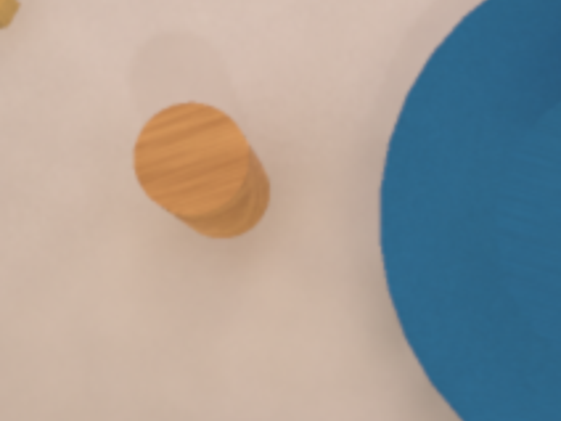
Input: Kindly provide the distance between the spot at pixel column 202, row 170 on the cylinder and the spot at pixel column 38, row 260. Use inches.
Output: Approx. 3.7 inches.
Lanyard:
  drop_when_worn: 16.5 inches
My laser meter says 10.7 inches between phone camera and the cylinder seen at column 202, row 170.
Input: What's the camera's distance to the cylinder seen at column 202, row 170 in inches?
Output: 10.7 inches.
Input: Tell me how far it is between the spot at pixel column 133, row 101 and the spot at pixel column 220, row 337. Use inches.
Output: Approx. 4.1 inches.
